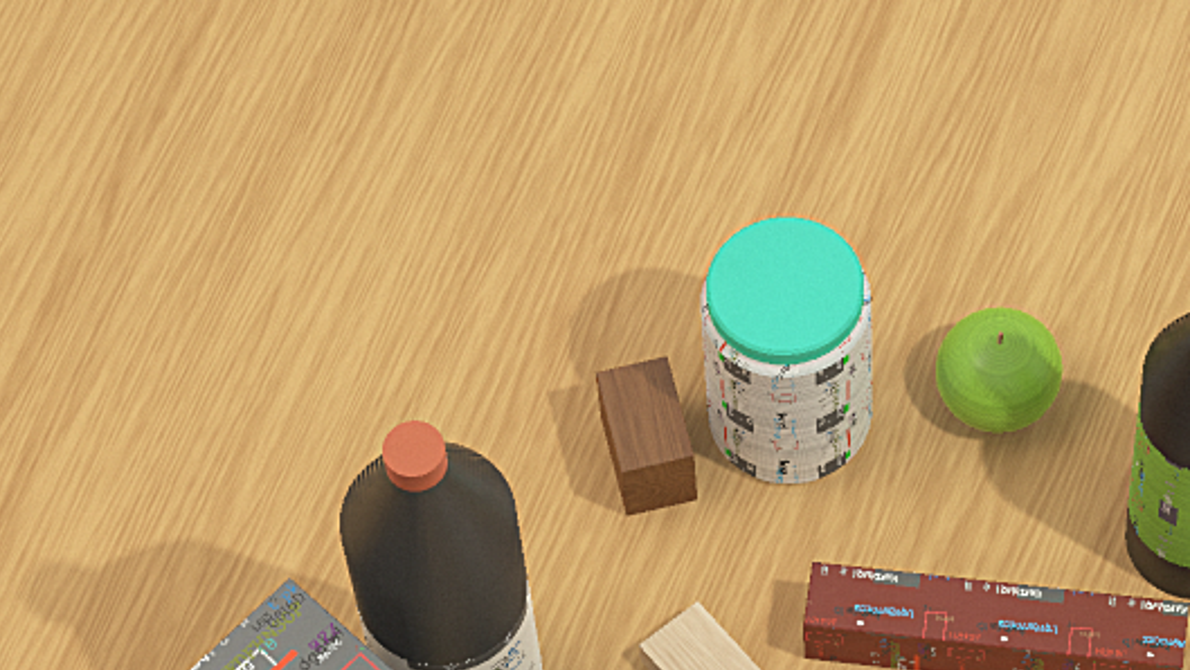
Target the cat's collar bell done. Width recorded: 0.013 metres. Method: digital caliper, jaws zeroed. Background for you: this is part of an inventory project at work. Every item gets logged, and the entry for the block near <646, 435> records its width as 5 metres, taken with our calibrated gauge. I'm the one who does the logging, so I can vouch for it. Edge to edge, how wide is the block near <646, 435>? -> That 5 metres doesn't fit this picture. I'd estimate 0.04 metres.
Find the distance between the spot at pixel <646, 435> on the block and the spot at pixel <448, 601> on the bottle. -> Around 0.26 metres
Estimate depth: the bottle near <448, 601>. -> Around 2.28 metres
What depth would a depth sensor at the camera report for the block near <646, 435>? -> Around 2.5 metres
